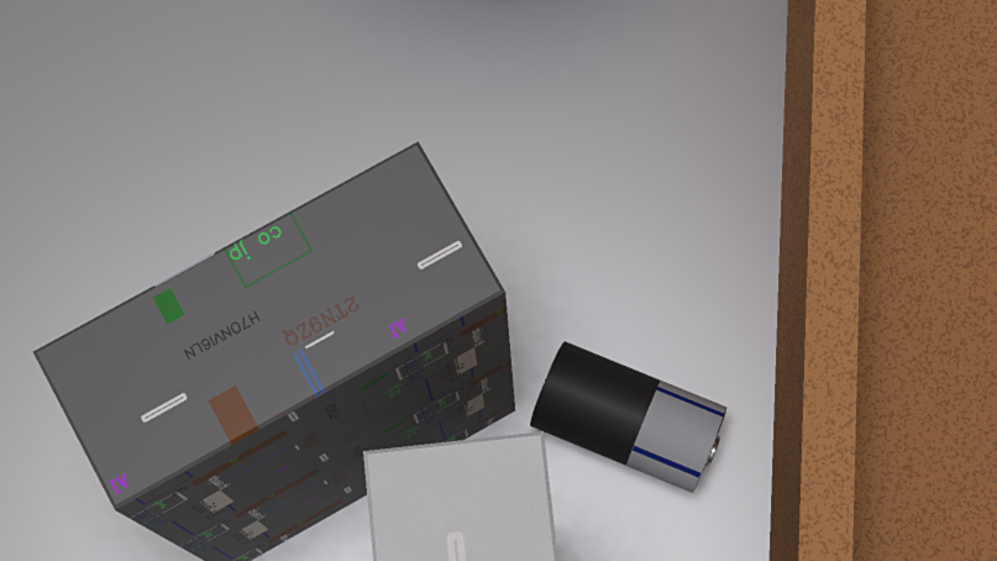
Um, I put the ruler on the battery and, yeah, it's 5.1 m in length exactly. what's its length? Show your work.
5.1 m can't be right, so I'll go by the picture.
Depth ~ 59.7 cm
Edge pixels: (544, 381), (714, 451)
Size in pixels = sqrt((714 - 544)**2 + (451 - 381)**2) = 184 px
Focal length ~ 2160 px
Real size = depth * size in pixels / focal length = 59.7 * 184 / 2160 = 5.1 cm
